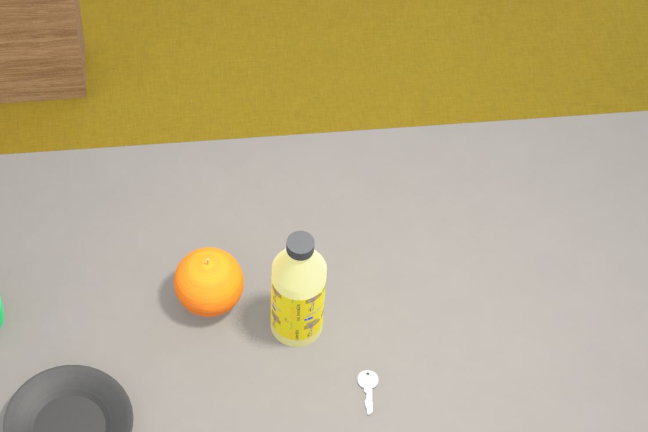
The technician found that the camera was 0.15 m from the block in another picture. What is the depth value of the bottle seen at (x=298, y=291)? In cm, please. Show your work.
Physical size ≈ 5.9 cm
Opposite edges: (271, 287), (325, 290)
Size in pixels = √((325 − 271)² + (290 − 287)²) = 54 px
Focal length ≈ 1480 px
Depth = focal length × physical size ÷ size in pixels = 1480 × 5.9 ÷ 54 = 161.7 cm
